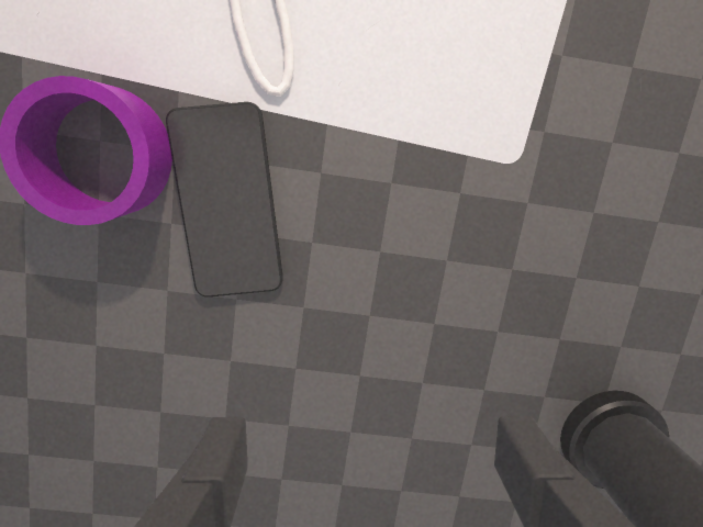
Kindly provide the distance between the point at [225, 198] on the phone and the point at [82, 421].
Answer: 0.238 meters
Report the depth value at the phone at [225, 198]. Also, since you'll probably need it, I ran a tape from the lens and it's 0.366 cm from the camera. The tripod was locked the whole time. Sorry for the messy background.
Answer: That 0.366 cm doesn't fit this picture. I'd estimate 0.366 meters.
